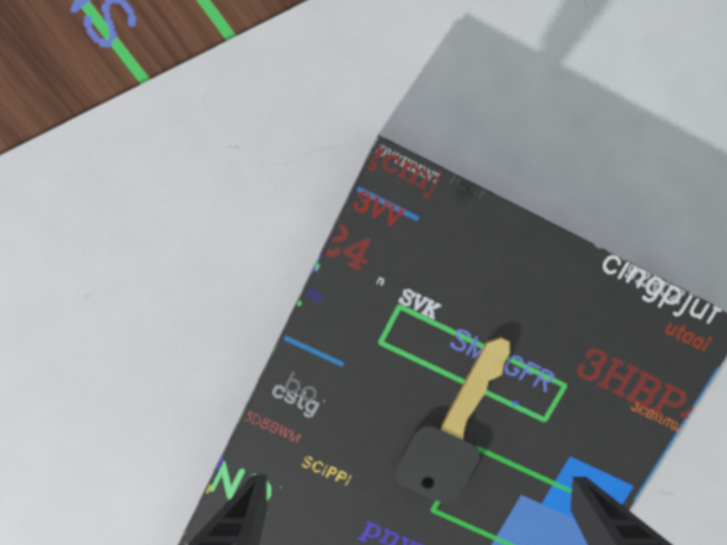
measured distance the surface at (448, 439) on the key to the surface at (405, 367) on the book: 1 inch
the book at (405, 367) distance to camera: 8.5 inches
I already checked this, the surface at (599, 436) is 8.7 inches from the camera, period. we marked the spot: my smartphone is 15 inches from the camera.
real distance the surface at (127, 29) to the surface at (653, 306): 6.6 inches
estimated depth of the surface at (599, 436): 8.7 inches
